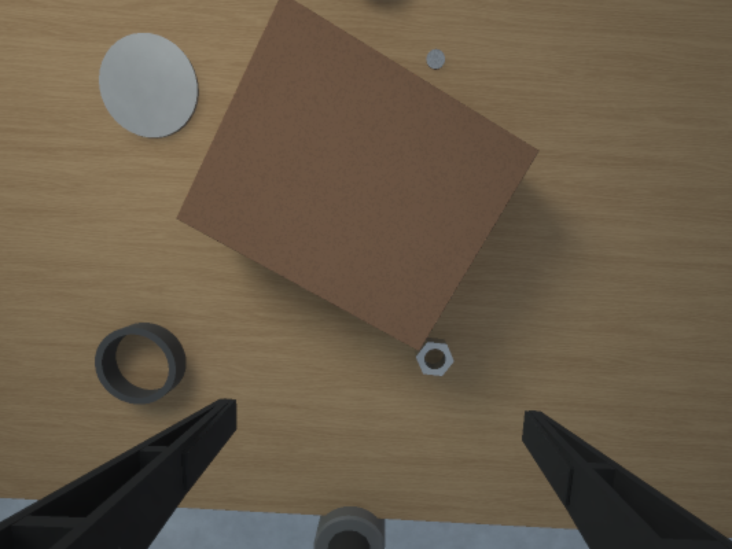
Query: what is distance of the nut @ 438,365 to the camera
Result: 0.455 meters
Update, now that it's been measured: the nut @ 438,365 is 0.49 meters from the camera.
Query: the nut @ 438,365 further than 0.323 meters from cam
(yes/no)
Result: Yes
